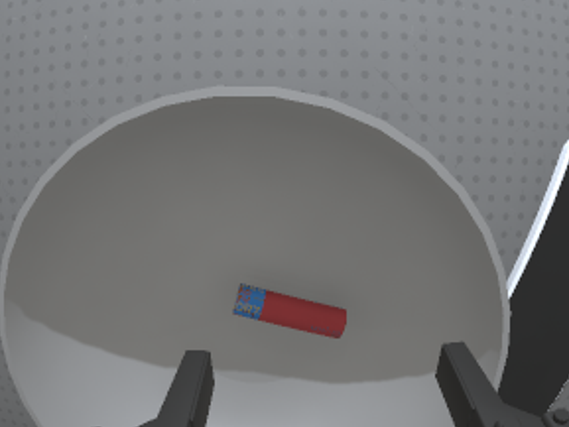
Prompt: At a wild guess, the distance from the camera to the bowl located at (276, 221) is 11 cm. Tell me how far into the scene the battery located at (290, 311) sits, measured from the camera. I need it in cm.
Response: 18.5 centimeters

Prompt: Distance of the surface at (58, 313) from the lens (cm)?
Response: 16.9 centimeters

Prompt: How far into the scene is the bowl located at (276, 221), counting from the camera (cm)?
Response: 19 centimeters

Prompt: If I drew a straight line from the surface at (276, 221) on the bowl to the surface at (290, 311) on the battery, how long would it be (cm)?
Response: 4 centimeters

